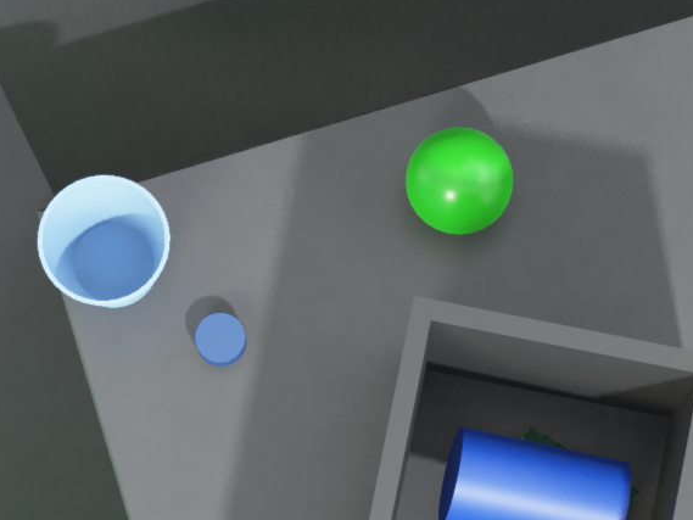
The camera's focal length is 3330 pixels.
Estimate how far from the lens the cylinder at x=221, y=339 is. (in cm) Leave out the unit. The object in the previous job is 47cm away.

230

